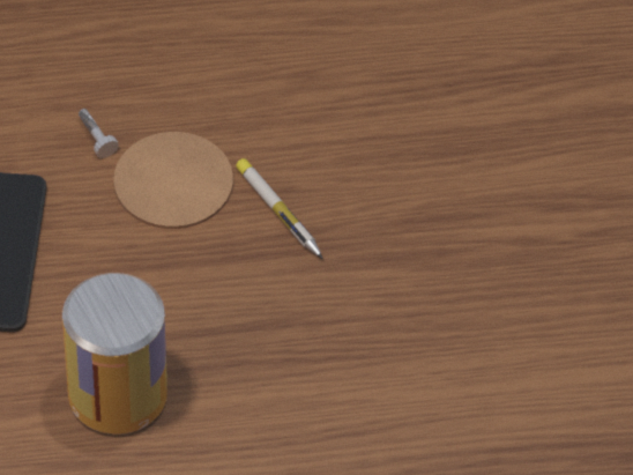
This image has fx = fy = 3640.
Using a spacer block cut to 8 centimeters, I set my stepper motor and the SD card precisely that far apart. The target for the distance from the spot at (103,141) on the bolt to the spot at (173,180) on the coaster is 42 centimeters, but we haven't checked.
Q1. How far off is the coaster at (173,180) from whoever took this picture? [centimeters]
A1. Around 284 centimeters

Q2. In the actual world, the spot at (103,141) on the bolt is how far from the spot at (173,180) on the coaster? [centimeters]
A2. Around 6 centimeters

